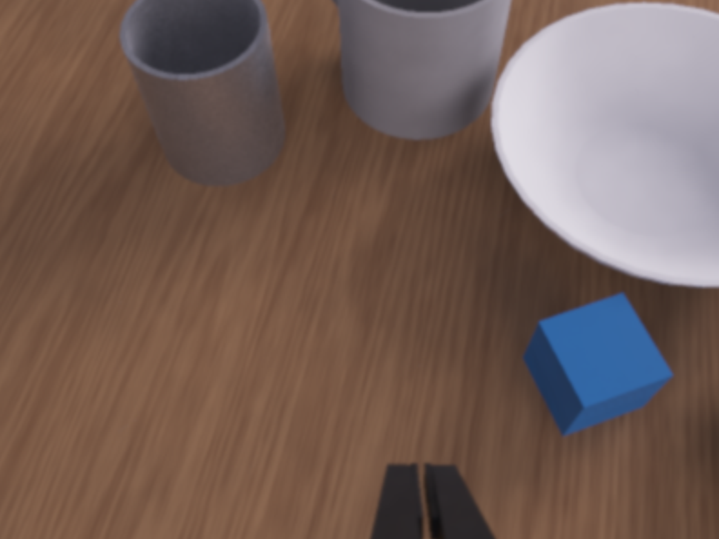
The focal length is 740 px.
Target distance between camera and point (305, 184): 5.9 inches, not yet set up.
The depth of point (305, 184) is 15.7 inches.
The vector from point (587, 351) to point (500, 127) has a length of 4.7 inches.
